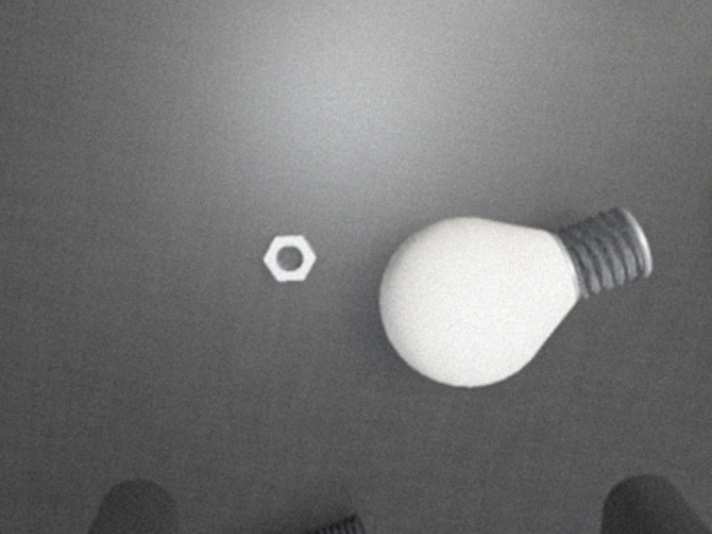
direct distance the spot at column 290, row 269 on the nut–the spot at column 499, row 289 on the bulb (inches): 3
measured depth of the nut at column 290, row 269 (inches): 11
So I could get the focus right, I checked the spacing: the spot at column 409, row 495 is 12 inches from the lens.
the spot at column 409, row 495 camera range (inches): 12
